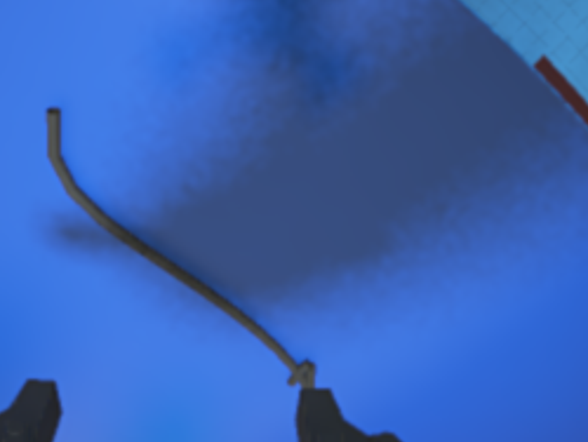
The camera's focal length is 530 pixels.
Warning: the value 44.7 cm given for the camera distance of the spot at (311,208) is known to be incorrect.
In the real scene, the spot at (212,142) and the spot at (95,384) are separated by 21.1 cm, point to point.
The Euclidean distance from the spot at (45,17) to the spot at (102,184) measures 7.8 cm.
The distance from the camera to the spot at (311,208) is 22.6 cm.
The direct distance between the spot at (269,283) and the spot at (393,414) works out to 15 cm.
